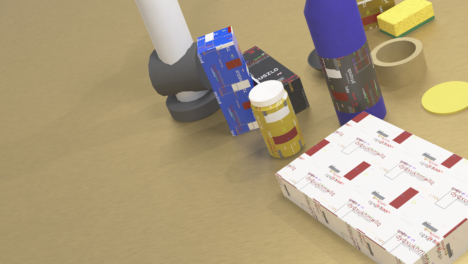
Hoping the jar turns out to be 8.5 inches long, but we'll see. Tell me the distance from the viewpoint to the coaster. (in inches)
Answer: 47.3
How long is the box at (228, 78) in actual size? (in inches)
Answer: 8.1
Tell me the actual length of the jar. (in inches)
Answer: 5.6
